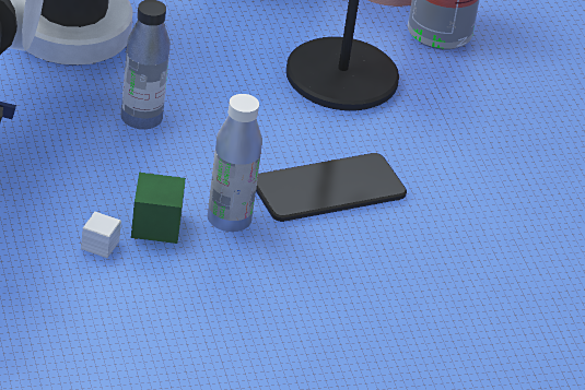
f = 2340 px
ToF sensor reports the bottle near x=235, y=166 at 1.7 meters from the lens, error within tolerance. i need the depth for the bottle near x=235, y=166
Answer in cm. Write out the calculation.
Distance from the camera = 170.0 cm (as stated)
No estimate is needed, so the answer is 170.0 cm.
